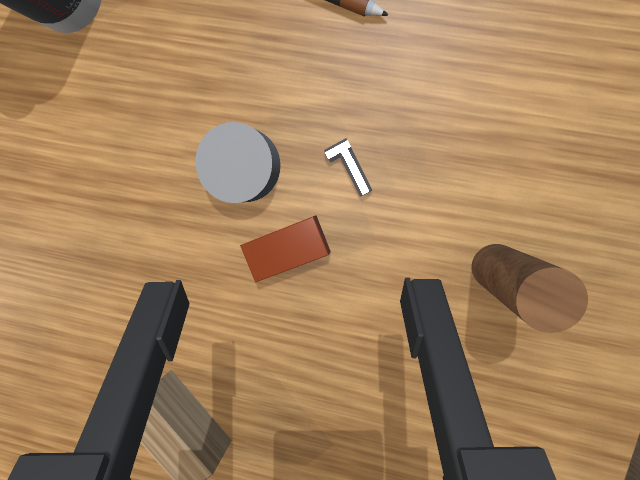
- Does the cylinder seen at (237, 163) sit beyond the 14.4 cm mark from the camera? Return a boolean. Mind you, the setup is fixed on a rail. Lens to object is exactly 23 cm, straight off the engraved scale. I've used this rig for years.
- true
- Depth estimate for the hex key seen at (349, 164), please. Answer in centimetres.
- roughly 23.5 cm
